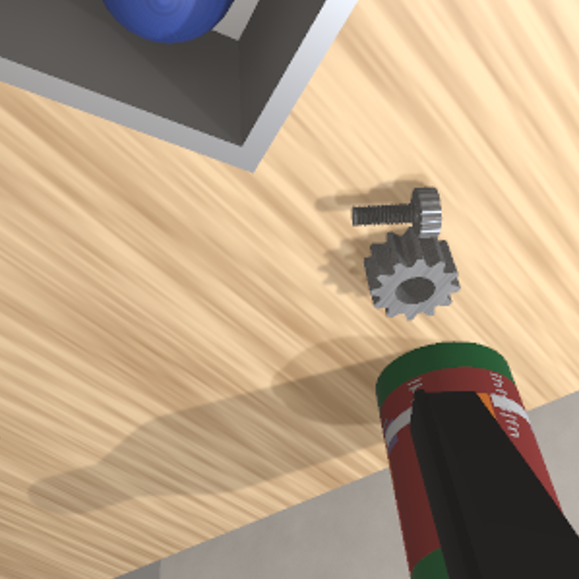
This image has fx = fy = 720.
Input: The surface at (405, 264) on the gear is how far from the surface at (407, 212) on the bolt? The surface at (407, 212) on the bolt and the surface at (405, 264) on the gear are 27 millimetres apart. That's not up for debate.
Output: 27 millimetres
